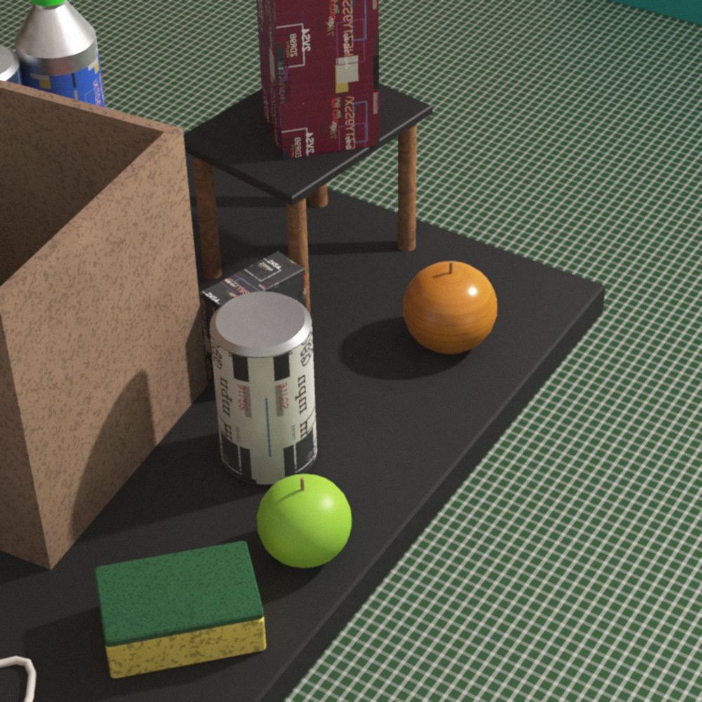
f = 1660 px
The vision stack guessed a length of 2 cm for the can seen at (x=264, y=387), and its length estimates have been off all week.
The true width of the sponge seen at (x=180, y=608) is 9.6 cm.
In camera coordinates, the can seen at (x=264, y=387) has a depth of 106.5 cm.
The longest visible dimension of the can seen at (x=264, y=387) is 13.2 cm.
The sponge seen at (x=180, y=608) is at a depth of 99.7 cm.
